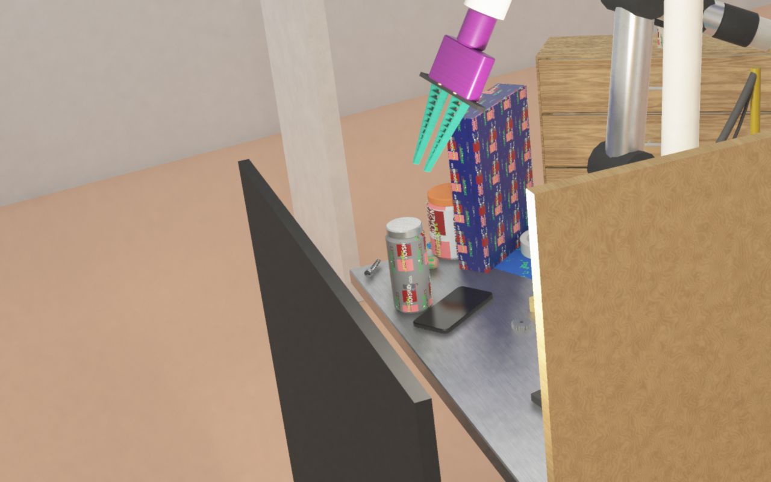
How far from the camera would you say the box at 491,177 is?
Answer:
around 2.12 meters
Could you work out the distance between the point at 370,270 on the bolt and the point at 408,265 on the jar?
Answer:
around 0.2 meters
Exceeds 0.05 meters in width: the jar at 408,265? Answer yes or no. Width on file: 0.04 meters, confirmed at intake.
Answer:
no
